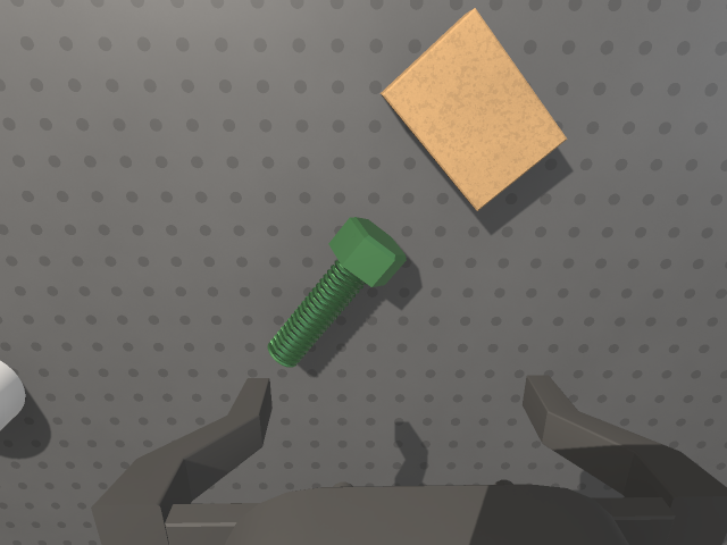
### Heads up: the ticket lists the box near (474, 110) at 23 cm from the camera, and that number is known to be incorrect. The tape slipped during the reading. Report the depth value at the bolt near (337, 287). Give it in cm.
The scene depth at the bolt near (337, 287) is 24 cm.

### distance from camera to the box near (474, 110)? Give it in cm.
The camera sees the box near (474, 110) at a depth of 21 cm.

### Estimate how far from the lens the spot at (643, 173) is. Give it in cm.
Along the camera's viewing axis, the spot at (643, 173) is 24 cm out.

